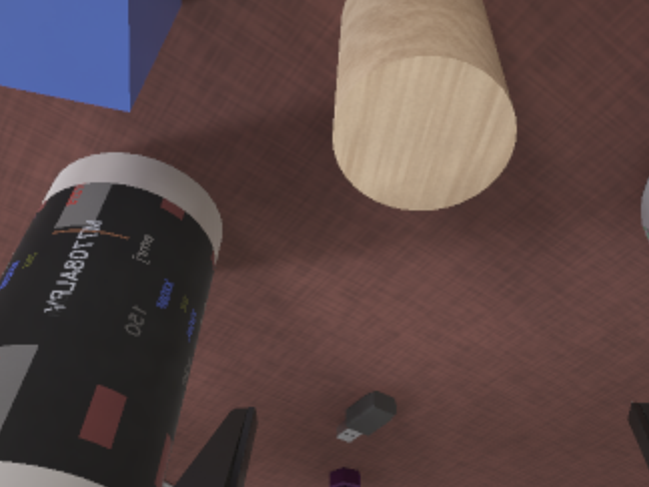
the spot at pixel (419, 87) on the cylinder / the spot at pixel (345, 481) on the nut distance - 262 mm
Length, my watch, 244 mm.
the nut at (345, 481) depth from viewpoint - 339 mm
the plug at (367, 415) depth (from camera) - 290 mm
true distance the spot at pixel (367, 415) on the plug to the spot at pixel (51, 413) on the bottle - 170 mm
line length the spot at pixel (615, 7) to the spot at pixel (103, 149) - 155 mm
